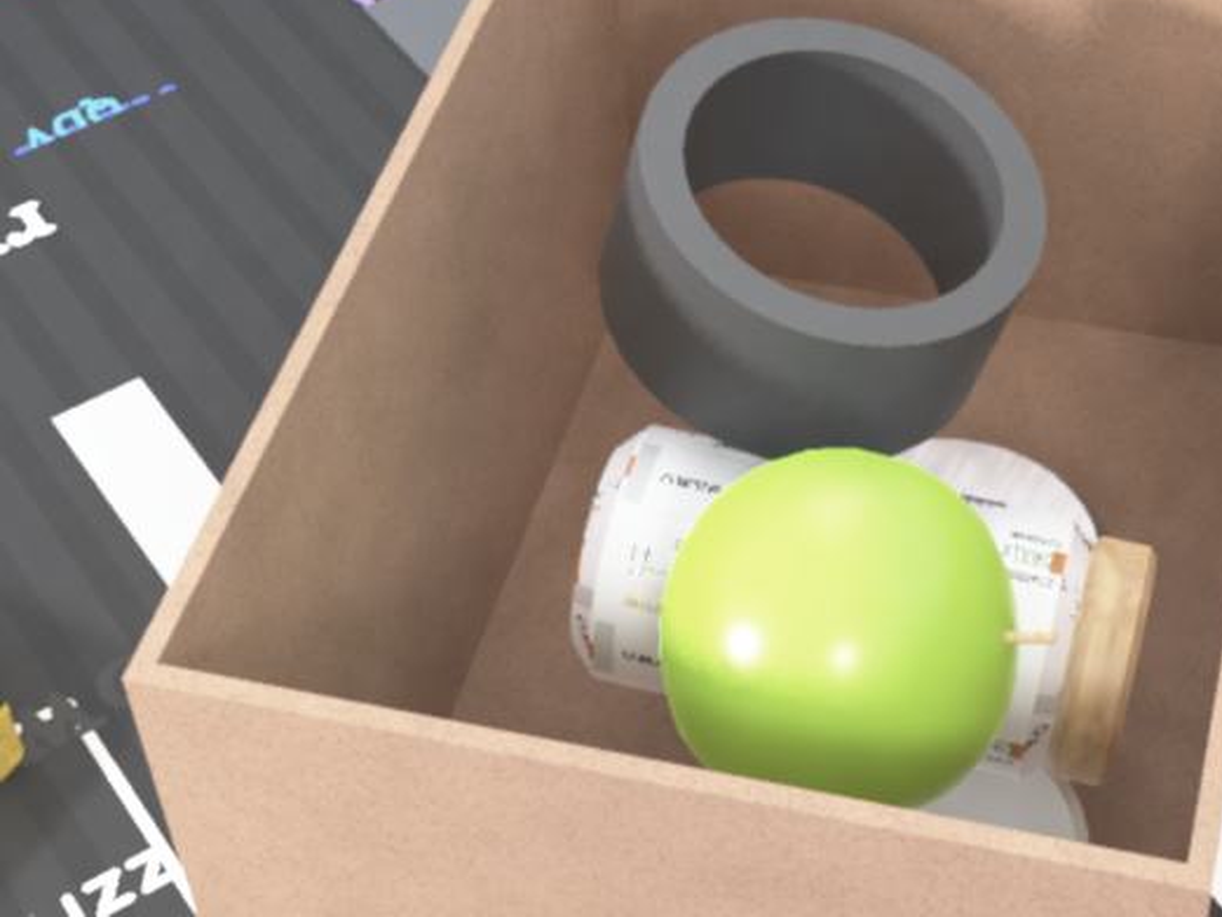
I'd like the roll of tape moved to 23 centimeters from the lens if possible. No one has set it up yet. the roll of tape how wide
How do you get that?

Depth: about 61.3 cm
Edge pixels: (631, 150), (1000, 334)
Apparent size = sqrt((1000 - 631)^2 + (334 - 150)^2) = 412 px
Focal length: about 2730 px
True size = depth * apparent size / focal length = 61.3 * 412 / 2730 = 9.3 cm
